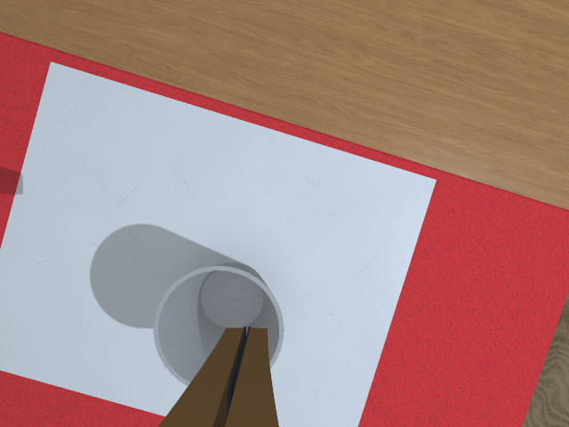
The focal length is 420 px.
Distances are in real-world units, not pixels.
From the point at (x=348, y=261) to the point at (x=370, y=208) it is 4.9 cm.
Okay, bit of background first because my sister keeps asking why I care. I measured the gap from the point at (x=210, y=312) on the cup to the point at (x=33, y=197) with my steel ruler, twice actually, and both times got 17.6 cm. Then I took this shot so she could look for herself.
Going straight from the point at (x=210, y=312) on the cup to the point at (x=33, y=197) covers 17.6 cm.
